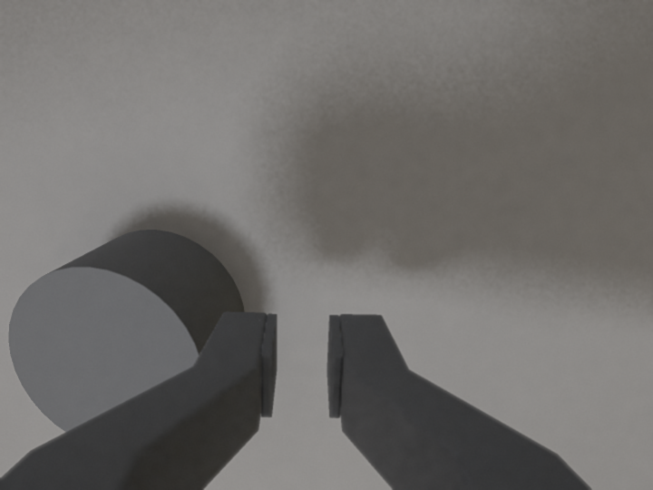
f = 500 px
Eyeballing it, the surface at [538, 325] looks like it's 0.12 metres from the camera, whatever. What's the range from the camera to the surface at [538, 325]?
0.133 metres.
